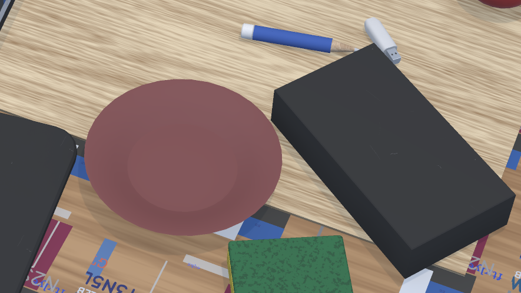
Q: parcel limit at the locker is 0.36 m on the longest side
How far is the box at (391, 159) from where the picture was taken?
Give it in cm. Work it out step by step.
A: Actual size ~ 10.9 cm
Endpoints: (339, 200), (440, 114)
Size in pixels = sqrt((440 - 339)**2 + (200 - 114)**2) = 133 px
Focal length ~ 1690 px
Distance = focal length * actual size / size in pixels = 1690 * 10.9 / 133 = 138.5 cm
